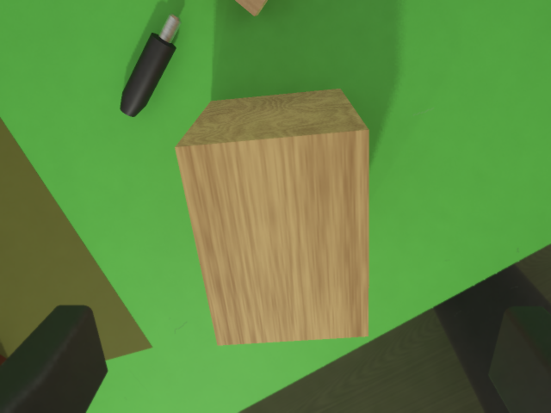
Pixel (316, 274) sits 0.142 m from the camera.
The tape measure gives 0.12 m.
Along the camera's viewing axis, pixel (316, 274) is 0.12 m out.
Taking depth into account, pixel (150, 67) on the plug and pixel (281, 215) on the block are 0.073 m apart.
